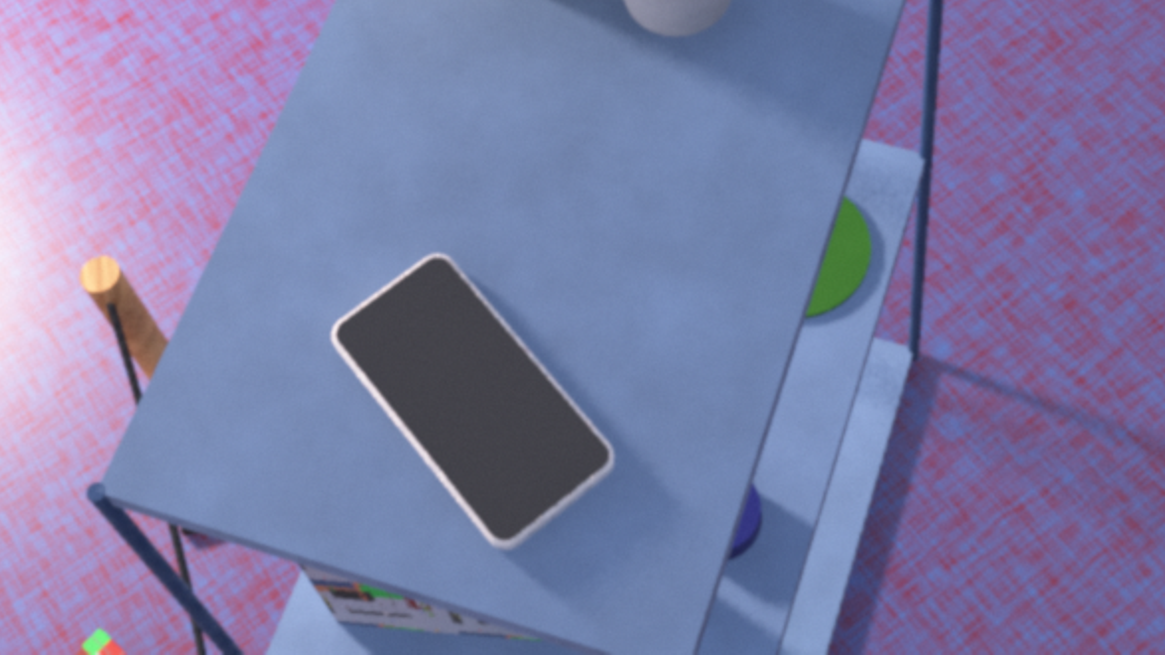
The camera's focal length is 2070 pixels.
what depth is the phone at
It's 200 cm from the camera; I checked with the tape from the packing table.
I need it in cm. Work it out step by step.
Depth: about 200.0 cm (as stated)
Answer: 200.0 cm
